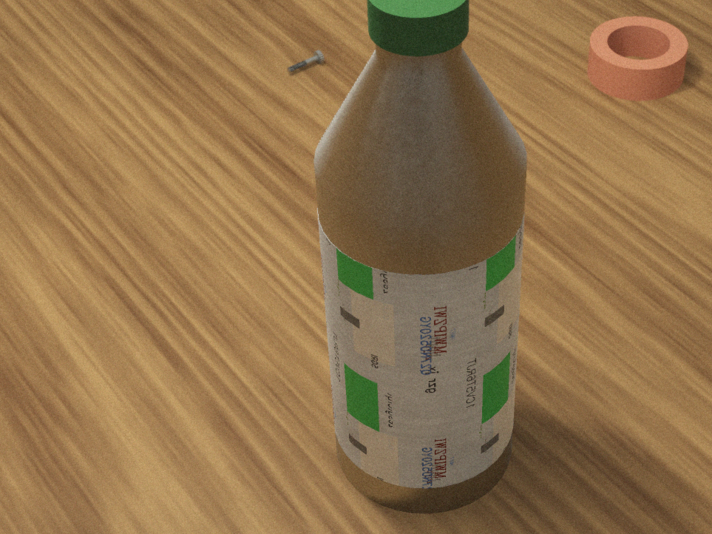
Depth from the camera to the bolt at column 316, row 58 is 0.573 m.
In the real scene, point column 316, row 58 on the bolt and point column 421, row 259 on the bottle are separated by 0.256 m, point to point.
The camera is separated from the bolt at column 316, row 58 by 0.573 m.
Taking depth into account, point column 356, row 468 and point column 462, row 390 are 0.051 m apart.
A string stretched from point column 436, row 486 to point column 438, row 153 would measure 0.113 m.
